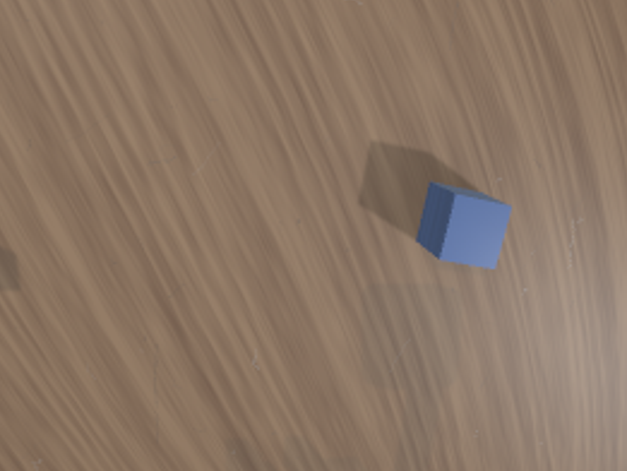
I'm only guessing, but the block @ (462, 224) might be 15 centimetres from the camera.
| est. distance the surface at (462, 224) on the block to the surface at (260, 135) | 7.8 centimetres. |
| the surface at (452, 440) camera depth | 25.1 centimetres. |
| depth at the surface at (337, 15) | 19 centimetres. |
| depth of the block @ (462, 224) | 19.4 centimetres. |
